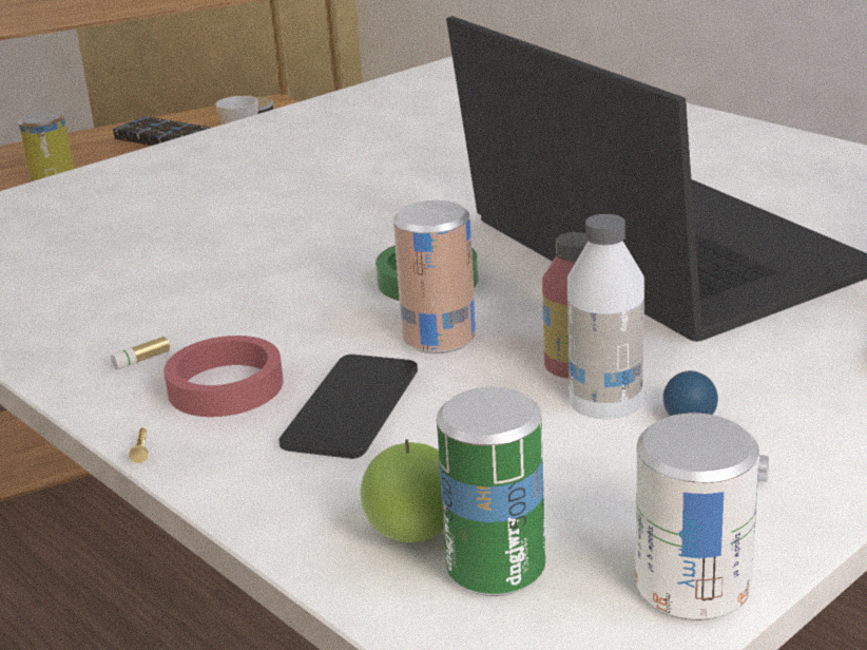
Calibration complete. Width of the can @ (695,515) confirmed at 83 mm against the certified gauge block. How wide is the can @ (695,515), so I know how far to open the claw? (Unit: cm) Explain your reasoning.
Physical size ≈ 8.3 cm (as stated)
There's nothing to calculate: the width is 8.3 cm.
